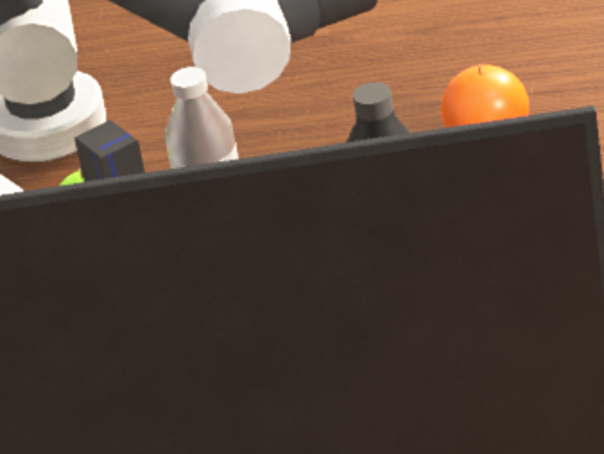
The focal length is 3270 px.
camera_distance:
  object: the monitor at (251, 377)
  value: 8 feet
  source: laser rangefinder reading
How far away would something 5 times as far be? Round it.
40 feet.

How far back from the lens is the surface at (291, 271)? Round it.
8 feet.

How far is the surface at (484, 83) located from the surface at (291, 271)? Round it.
2 feet.

